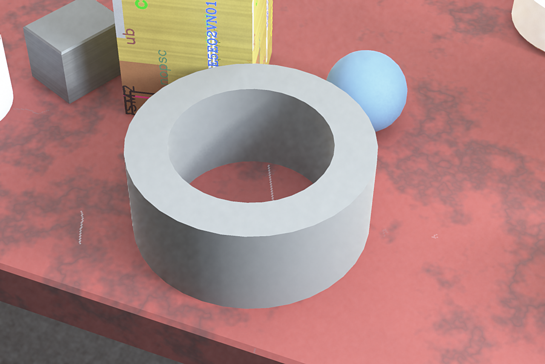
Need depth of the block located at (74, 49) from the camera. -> Around 0.543 m.
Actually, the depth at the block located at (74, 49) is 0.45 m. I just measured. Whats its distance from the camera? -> 0.45 m.
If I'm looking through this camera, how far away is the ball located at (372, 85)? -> Around 0.43 m.
